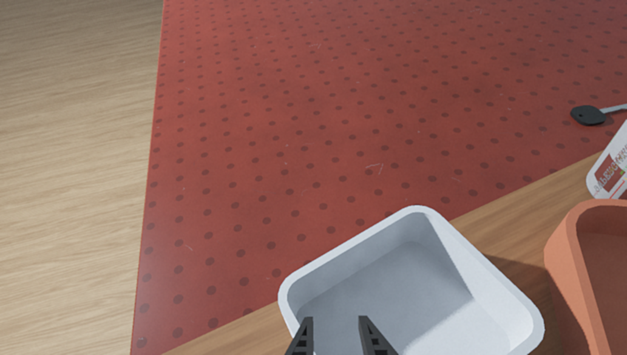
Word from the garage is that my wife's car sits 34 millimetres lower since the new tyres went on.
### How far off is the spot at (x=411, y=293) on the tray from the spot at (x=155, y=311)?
179 millimetres

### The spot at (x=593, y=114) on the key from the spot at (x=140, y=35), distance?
2300 millimetres

